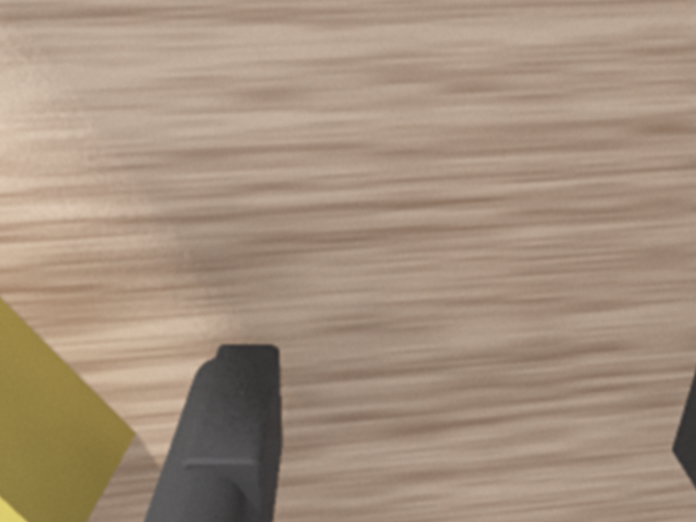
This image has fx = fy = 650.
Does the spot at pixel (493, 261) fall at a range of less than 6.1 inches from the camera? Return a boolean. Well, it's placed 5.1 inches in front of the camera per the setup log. True.
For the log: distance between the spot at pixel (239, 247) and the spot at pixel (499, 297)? 2.1 inches.
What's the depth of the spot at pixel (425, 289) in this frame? 5.1 inches.
